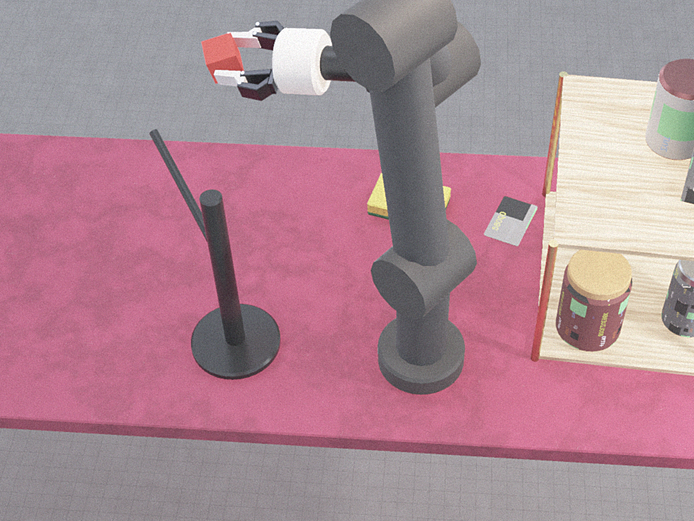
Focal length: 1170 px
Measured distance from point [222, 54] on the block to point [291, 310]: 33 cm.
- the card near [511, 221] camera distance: 149 cm
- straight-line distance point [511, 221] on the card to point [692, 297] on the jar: 28 cm
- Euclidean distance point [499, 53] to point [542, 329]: 139 cm
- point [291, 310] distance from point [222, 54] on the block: 33 cm
